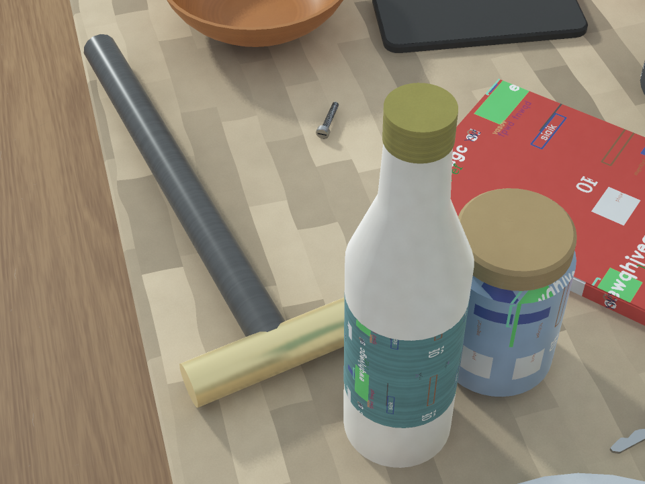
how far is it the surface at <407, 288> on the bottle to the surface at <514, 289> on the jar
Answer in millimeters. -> about 87 millimeters
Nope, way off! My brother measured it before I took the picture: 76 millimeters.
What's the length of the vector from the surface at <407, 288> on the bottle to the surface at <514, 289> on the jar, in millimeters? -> 76 millimeters
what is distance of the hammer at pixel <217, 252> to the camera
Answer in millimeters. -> about 574 millimeters
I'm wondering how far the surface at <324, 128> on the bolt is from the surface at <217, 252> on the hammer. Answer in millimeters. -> about 126 millimeters
